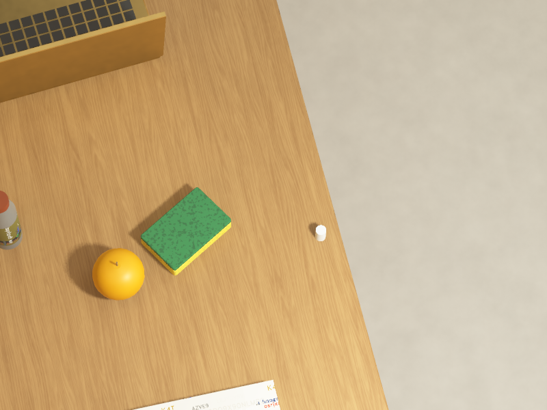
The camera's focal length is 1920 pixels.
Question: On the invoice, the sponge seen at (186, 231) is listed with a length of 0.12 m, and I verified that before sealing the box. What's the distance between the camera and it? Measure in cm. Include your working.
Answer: True size = 12.0 cm (given)
Endpoints: (155, 257), (216, 204)
Size in pixels = √((216 - 155)² + (257 - 204)²) = 81 px
Distance from the camera = focal length · true size / size in pixels = 1920 · 12.0 / 81 = 284.4 cm
